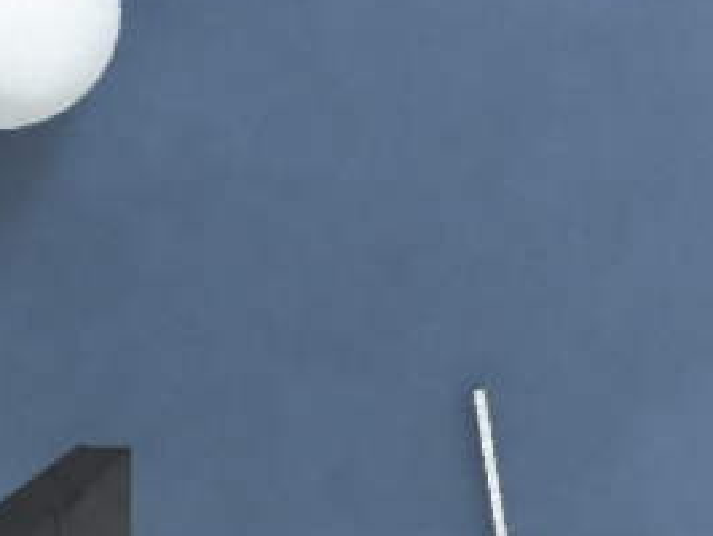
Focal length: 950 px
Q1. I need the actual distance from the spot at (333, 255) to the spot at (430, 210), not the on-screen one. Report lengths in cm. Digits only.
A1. 1.7

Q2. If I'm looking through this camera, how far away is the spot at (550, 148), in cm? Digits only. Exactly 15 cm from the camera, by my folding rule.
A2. 15

